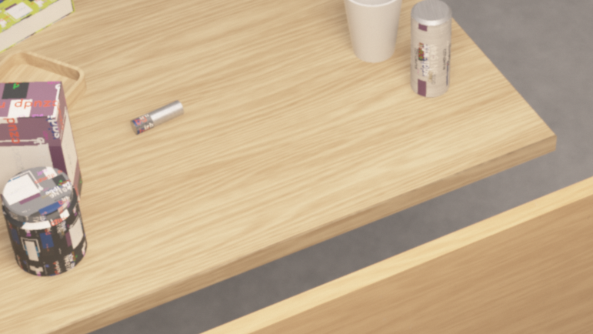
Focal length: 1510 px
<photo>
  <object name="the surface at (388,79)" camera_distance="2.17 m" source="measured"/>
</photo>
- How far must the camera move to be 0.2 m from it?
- 1.97 m
